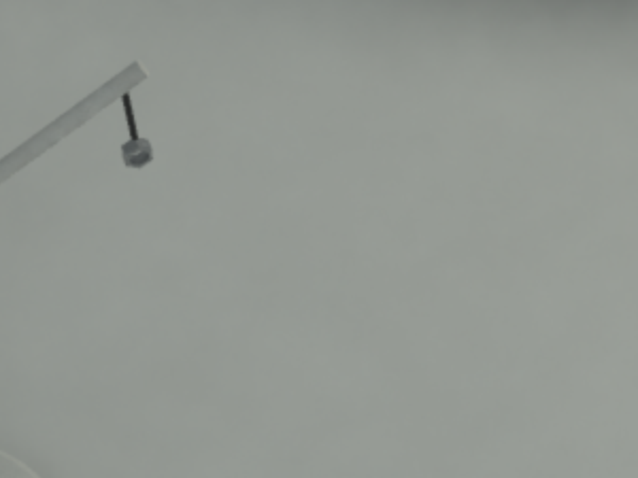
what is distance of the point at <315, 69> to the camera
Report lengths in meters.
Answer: 1.7m
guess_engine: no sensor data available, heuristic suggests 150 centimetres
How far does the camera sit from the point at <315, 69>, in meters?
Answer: 1.7m
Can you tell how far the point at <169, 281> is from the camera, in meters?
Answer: 1.63m
